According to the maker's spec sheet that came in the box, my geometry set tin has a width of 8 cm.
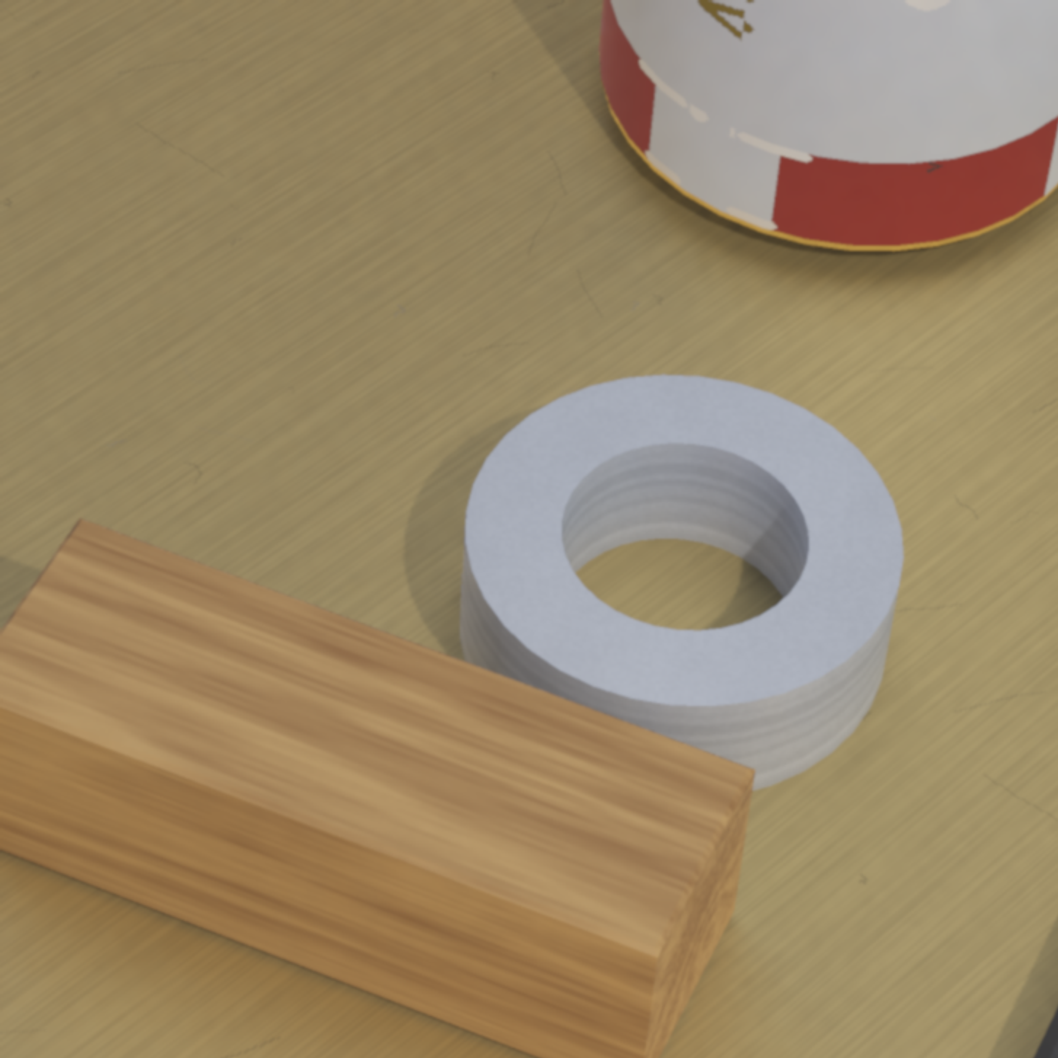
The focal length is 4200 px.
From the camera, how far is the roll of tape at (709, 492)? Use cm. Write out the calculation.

Actual size ≈ 5.7 cm
Edge pixels: (484, 467), (886, 647)
Size in the image = sqrt((886 - 484)^2 + (647 - 467)^2) = 440 px
Distance = focal length * actual size / size in the image = 4200 * 5.7 / 440 = 54.4 cm
